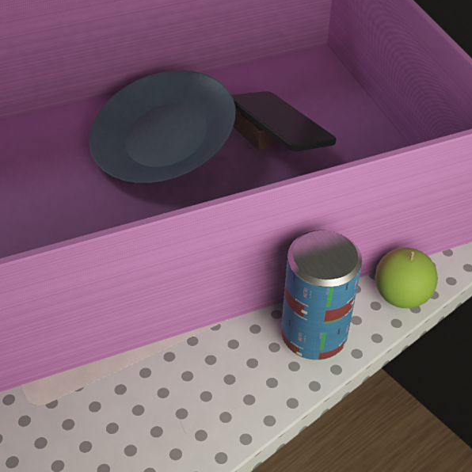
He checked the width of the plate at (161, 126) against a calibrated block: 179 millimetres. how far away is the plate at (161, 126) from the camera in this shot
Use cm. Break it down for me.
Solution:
Actual size = 17.9 cm (your figure)
Edge pixels: (95, 159), (229, 92)
Apparent size = sqrt((229 - 95)**2 + (159 - 92)**2) = 150 px
Focal length ~ 800 px
Distance = focal length * actual size / apparent size = 800 * 17.9 / 150 = 95.5 cm
